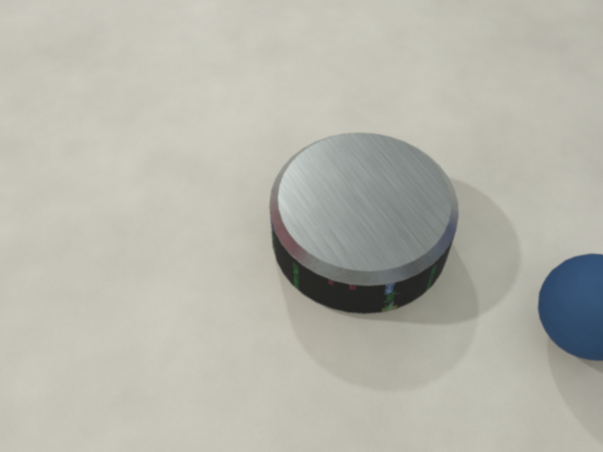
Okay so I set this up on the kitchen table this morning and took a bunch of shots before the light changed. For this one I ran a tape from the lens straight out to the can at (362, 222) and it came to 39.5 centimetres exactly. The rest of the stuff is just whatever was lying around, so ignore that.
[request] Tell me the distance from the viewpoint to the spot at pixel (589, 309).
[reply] 35.5 centimetres.
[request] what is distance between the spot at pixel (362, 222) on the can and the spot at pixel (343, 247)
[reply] 2.1 centimetres.
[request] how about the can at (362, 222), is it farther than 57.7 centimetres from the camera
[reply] Nope.
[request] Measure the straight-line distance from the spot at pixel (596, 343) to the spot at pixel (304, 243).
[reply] 16.5 centimetres.
